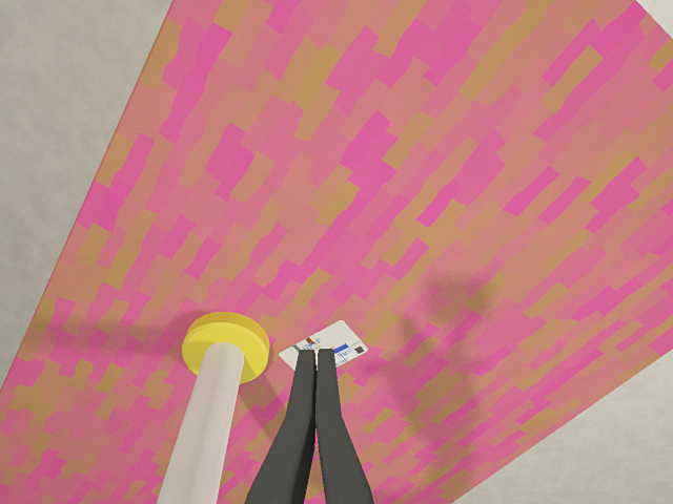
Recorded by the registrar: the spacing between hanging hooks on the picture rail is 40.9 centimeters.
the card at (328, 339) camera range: 48.8 centimeters
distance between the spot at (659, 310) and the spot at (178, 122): 51.1 centimeters
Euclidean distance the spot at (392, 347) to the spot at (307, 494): 29.8 centimeters
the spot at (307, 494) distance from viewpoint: 64 centimeters
